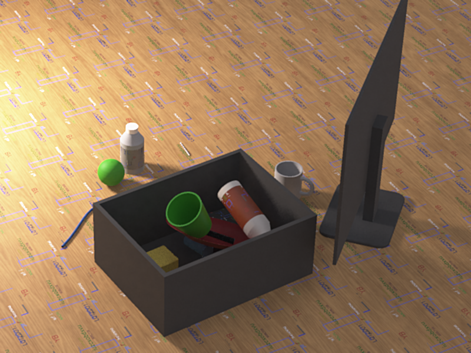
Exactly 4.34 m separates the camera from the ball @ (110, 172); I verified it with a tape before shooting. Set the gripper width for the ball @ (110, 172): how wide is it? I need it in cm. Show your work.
Distance from the camera ≈ 434.0 cm (from the question)
Endpoints: (98, 172), (124, 172)
Apparent size = 124 − 98 = 26 px
Focal length ≈ 1500 px
Actual size = distance from the camera × apparent size / focal length = 434.0 × 26 / 1500 = 7.5 cm
